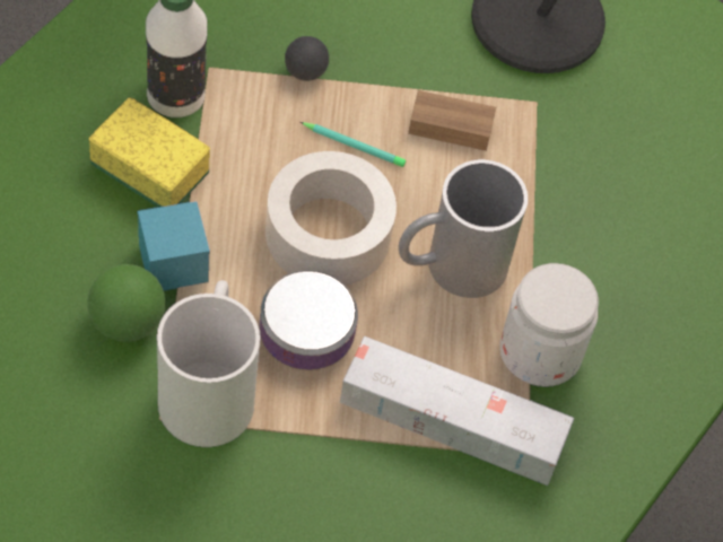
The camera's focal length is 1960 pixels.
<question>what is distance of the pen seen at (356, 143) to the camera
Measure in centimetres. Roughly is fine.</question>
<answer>182 cm</answer>
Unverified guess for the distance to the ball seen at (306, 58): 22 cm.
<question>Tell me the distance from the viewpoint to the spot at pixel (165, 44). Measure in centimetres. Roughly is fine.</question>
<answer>174 cm</answer>
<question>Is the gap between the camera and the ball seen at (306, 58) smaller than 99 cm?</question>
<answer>no</answer>
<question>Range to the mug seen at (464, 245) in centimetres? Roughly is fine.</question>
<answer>168 cm</answer>
